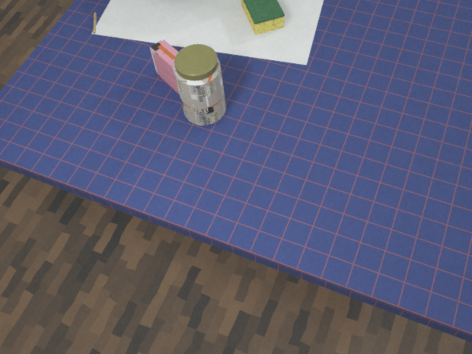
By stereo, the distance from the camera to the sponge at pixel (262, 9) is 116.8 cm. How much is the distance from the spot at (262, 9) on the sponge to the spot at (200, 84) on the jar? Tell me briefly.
It comes to 30.6 cm.
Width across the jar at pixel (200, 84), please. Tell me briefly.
7.8 cm wide.
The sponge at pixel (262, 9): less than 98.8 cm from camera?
no
